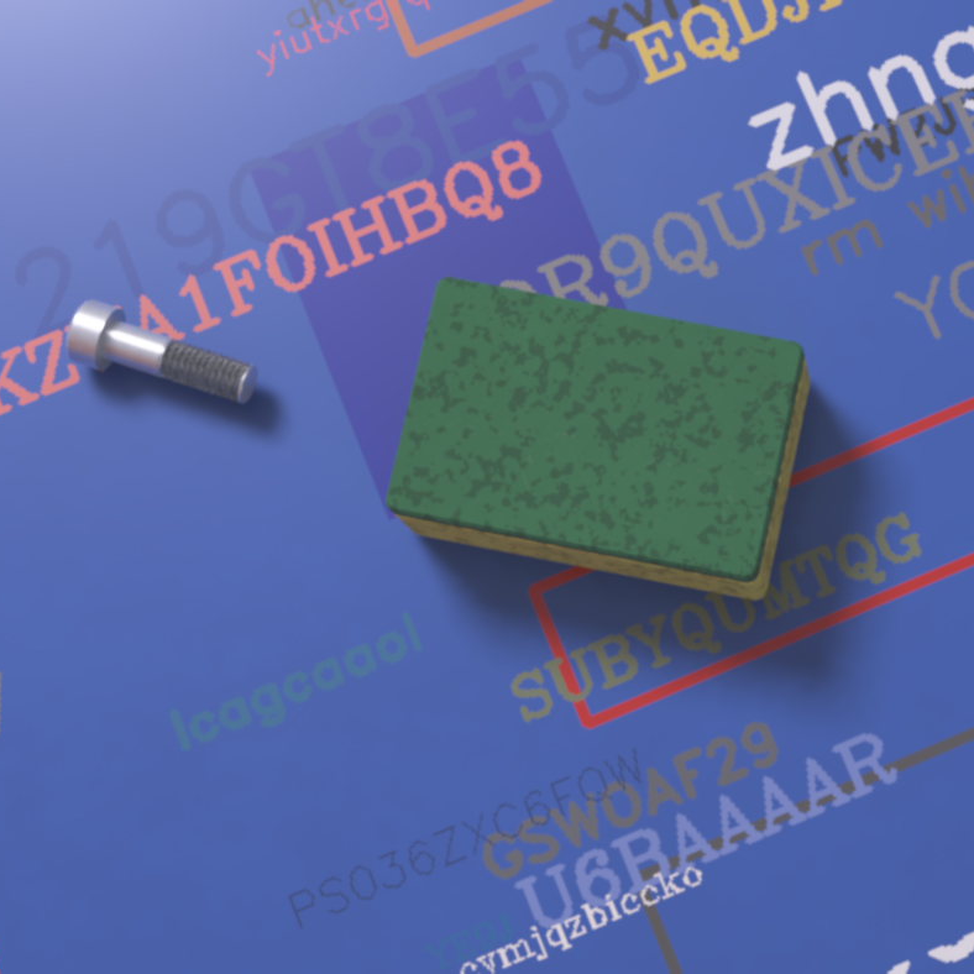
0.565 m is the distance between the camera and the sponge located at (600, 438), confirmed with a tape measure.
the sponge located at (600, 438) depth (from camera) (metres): 0.565
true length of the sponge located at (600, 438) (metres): 0.079
